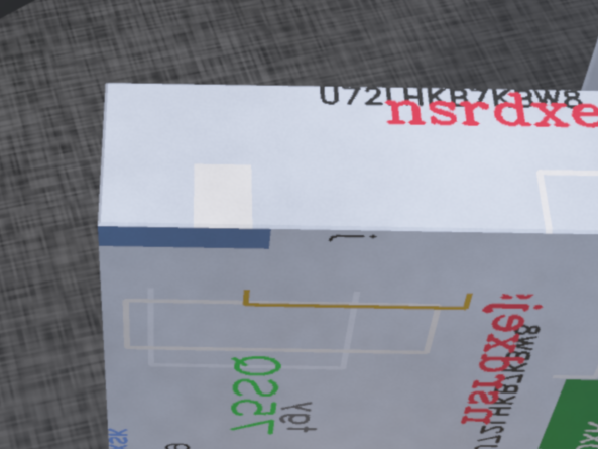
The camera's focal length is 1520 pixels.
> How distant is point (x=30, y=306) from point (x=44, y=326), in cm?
~1.4 cm
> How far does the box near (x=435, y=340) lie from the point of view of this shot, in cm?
~47 cm
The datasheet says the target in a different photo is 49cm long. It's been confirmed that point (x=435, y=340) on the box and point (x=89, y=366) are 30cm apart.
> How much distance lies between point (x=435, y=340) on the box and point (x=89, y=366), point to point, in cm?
30 cm
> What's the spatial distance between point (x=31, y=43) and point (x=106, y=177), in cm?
~45.9 cm
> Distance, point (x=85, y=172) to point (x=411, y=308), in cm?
~38.8 cm
